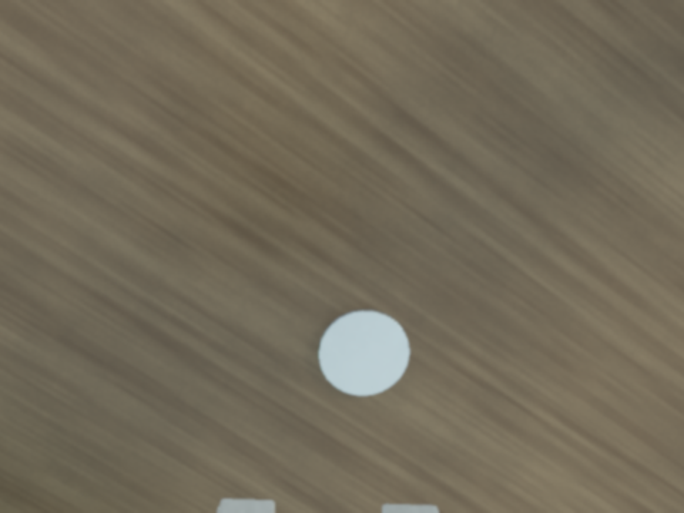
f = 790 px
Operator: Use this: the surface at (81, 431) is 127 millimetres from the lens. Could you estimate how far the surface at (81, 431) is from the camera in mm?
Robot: 127 millimetres
